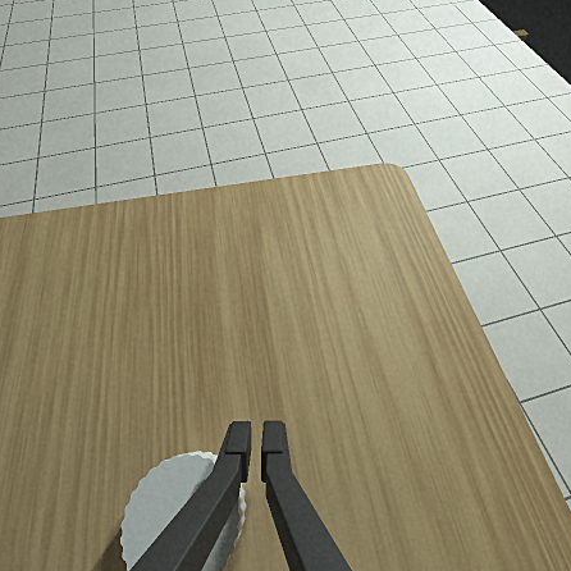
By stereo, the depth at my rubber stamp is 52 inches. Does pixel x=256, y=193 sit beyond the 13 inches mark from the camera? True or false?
False
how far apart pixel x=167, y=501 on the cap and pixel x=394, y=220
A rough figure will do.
Approximately 8 inches
